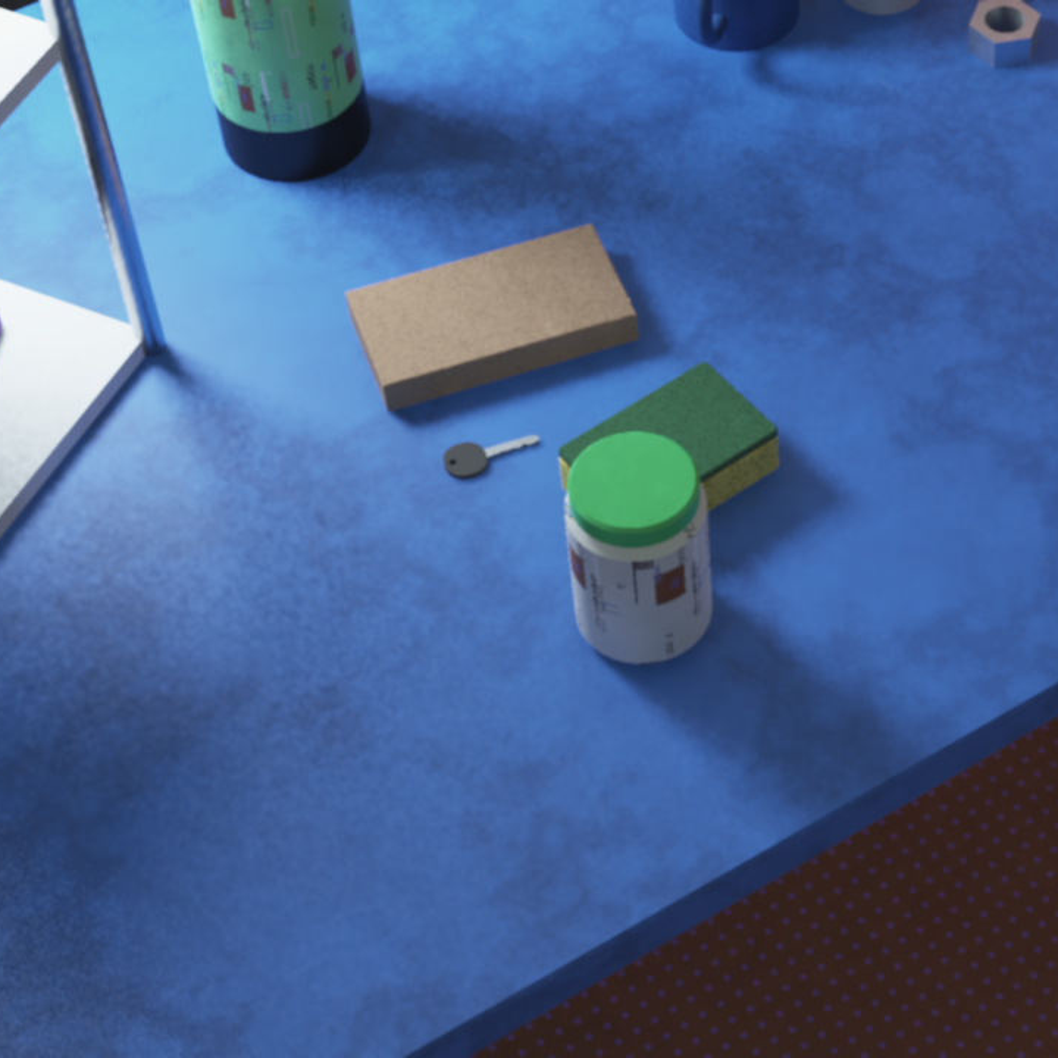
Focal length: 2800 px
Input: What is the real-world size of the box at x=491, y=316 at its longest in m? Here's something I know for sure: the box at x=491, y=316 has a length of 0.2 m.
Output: 0.2 m.
